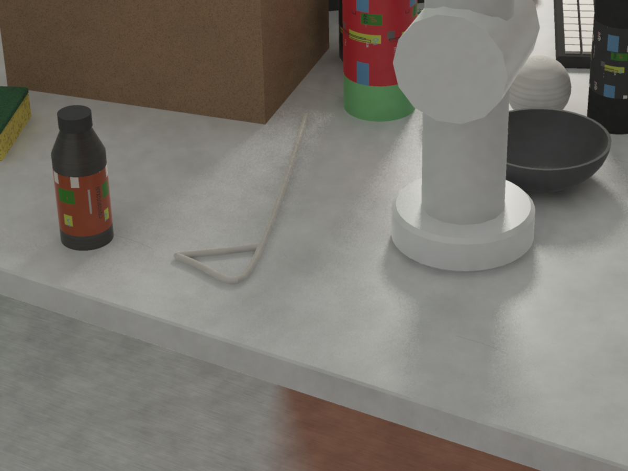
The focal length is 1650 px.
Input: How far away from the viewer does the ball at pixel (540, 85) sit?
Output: 5.4 feet
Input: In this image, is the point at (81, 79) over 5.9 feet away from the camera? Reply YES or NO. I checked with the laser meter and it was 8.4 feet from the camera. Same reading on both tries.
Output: YES
